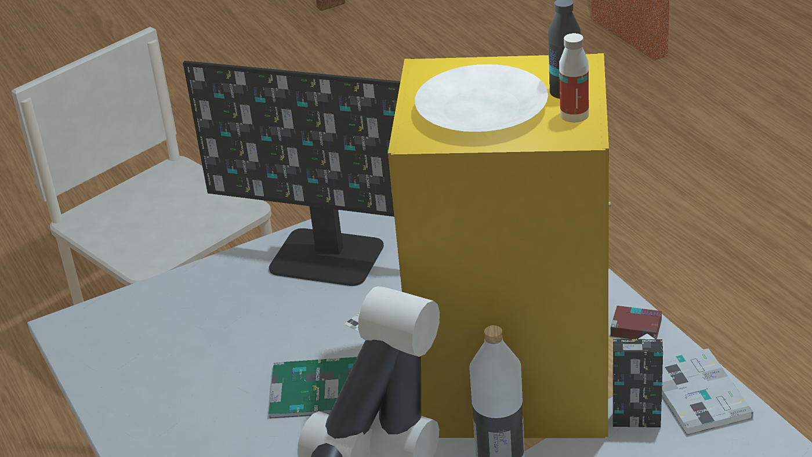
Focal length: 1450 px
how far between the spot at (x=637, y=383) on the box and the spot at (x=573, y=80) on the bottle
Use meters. approx. 0.6 m
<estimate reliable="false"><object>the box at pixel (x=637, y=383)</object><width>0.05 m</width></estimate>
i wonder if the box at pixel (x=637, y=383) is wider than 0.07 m yes
